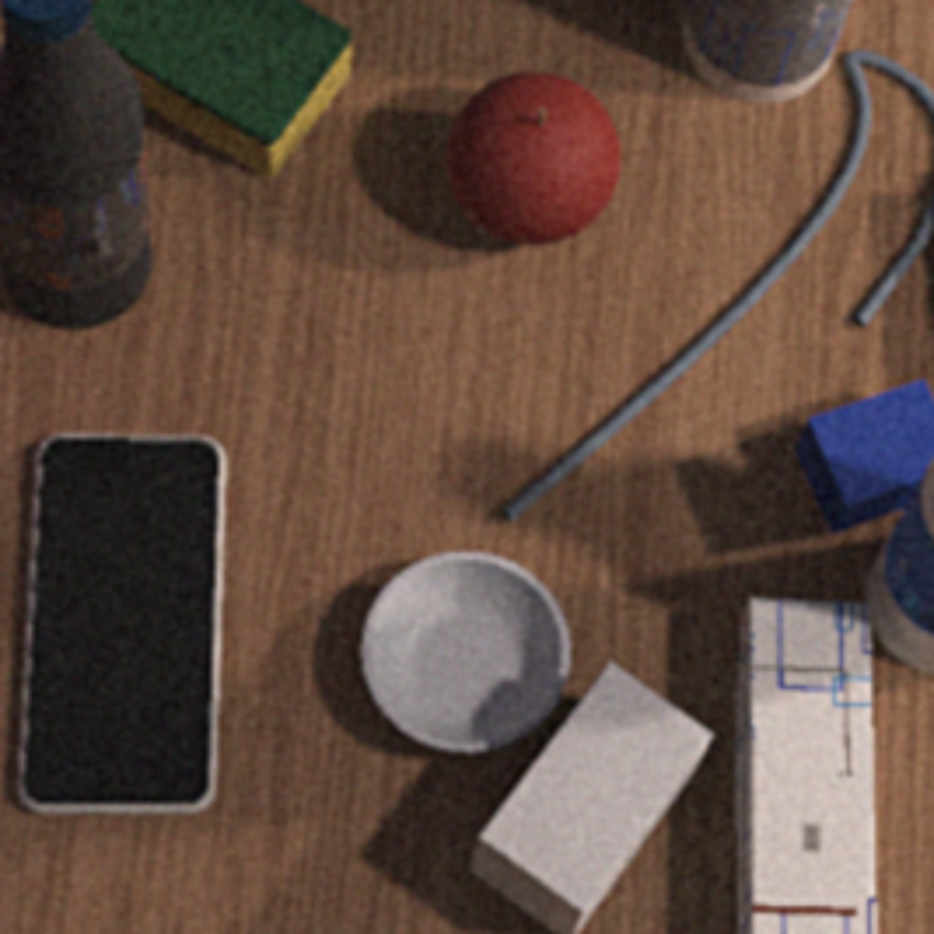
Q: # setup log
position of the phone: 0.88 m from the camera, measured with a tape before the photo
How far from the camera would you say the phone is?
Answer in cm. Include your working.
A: Distance from the camera = 88.0 cm (as stated)
Answer: 88.0 cm
